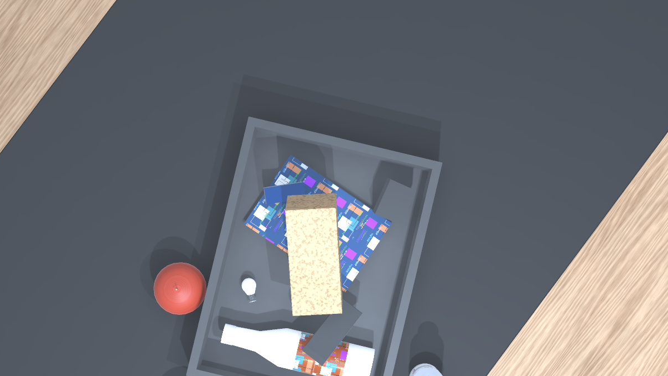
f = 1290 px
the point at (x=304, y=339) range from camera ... 2 m.
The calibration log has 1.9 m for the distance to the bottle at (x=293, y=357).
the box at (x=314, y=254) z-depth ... 1.8 m.
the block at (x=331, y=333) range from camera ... 1.9 m.
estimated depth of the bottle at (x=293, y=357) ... 1.9 m.
